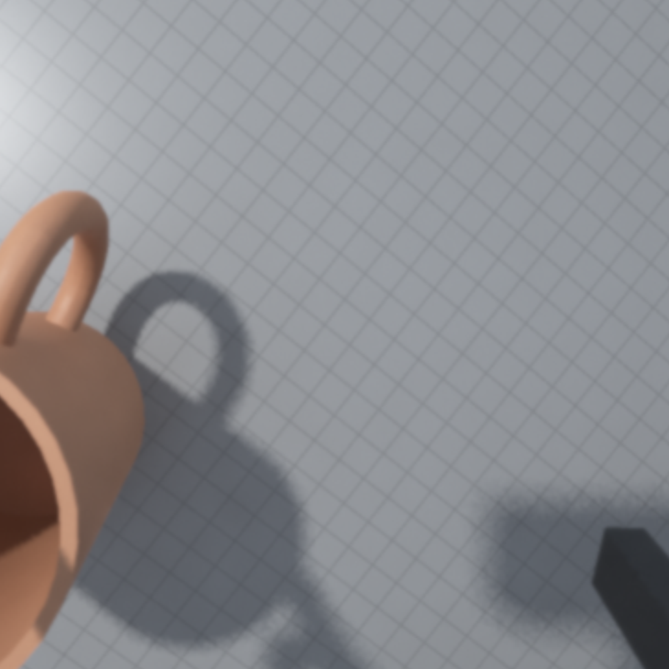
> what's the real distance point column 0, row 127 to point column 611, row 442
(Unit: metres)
approximately 0.244 m
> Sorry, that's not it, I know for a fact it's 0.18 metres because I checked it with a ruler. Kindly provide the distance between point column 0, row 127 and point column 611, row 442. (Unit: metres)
0.18 m
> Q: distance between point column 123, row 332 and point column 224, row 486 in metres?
approximately 0.048 m
